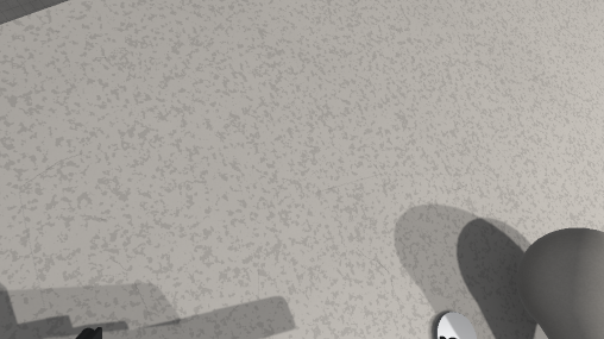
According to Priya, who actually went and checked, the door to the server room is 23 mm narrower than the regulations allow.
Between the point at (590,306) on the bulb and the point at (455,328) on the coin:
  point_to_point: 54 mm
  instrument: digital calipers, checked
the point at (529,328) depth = 234 mm.
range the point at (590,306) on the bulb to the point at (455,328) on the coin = 54 mm.
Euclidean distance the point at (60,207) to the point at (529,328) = 224 mm.
